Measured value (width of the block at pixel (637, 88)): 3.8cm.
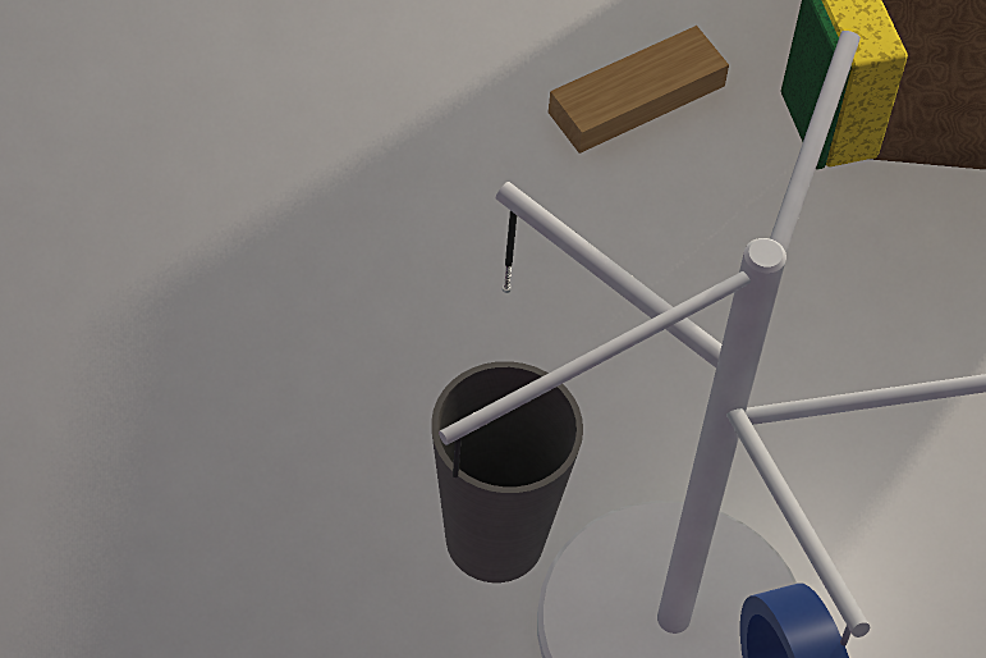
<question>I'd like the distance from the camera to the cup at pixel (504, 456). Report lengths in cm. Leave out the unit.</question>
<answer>97.2</answer>
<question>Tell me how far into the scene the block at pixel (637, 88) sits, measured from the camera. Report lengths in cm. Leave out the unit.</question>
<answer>135</answer>
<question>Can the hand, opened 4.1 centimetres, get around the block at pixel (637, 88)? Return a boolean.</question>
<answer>True</answer>
